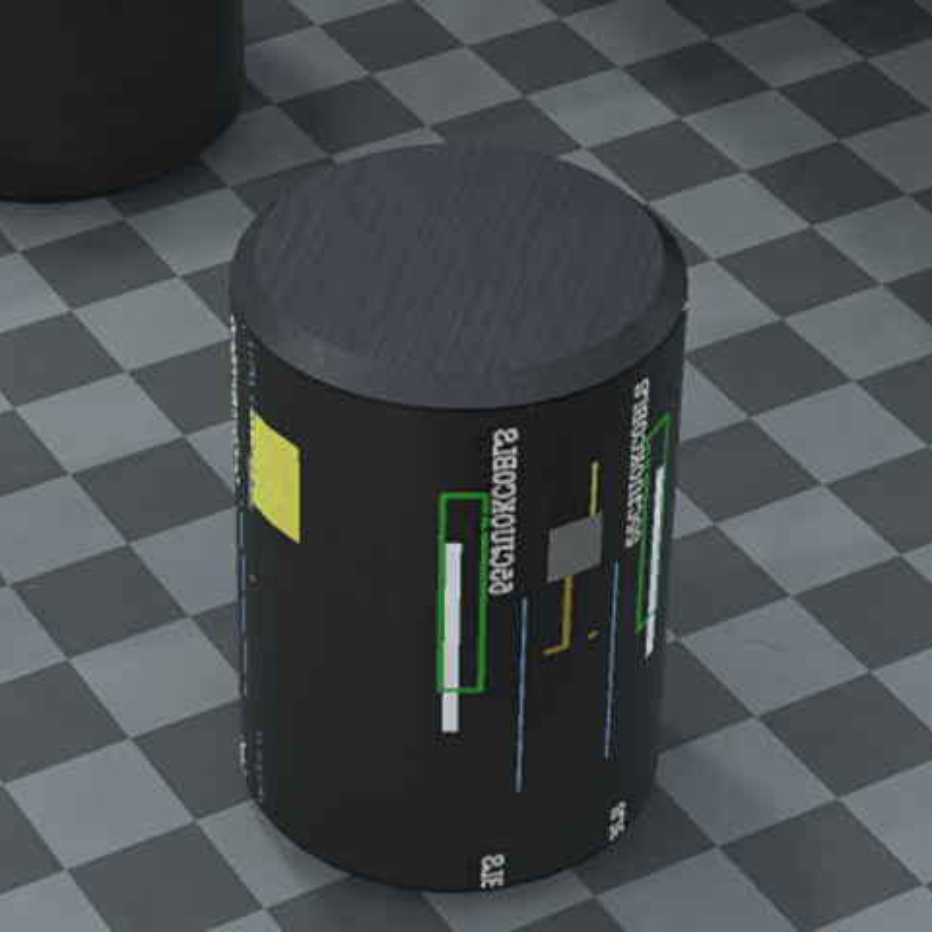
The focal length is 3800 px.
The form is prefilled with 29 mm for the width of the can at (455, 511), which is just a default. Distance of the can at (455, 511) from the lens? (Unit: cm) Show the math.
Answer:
True size ≈ 7.2 cm
Endpoints: (235, 518), (672, 518)
Size in the image = 672 - 235 = 437 px
Distance = focal length × true size / size in the image = 3800 × 7.2 / 437 = 62.6 cm
